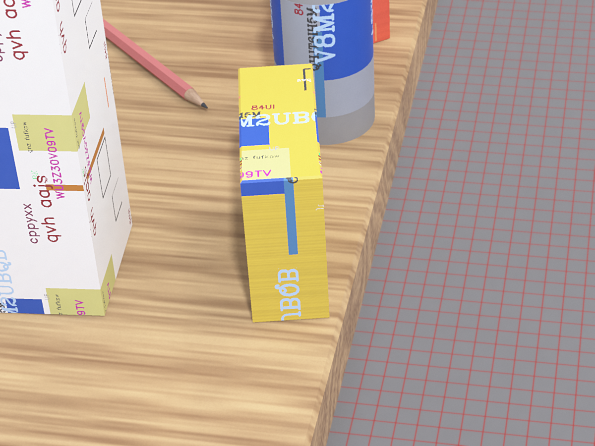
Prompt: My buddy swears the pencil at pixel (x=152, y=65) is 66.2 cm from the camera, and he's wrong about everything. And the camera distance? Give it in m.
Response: 0.762 metres

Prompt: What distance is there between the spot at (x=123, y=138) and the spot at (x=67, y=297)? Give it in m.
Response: 0.125 metres

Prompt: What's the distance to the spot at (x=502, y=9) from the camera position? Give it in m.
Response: 2.138 metres

